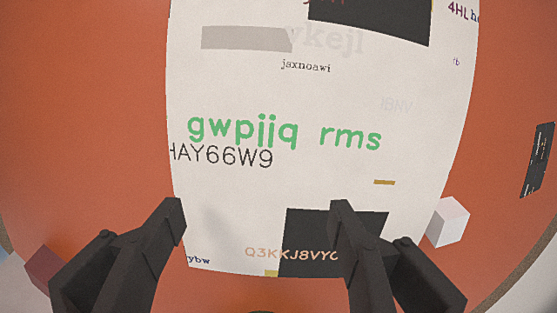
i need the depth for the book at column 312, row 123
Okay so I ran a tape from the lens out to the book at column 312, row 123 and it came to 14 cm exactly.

14 cm

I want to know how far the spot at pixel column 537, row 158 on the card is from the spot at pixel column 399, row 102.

28.6 cm

